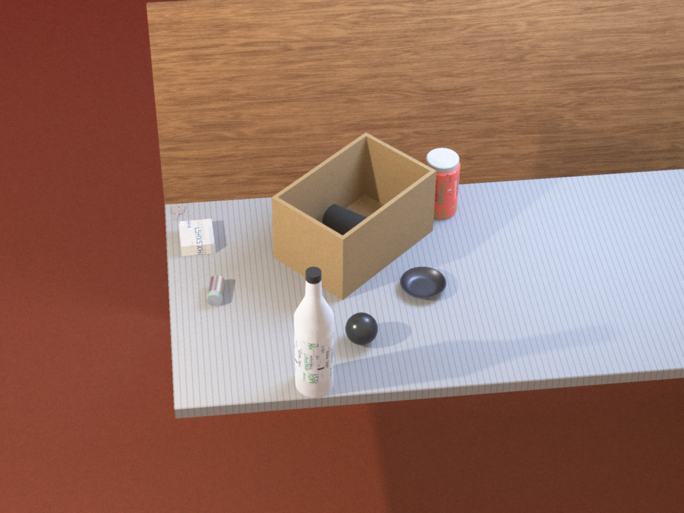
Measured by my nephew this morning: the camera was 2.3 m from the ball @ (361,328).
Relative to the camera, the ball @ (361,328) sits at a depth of 2.3 m.
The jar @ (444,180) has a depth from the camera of 2.49 m.
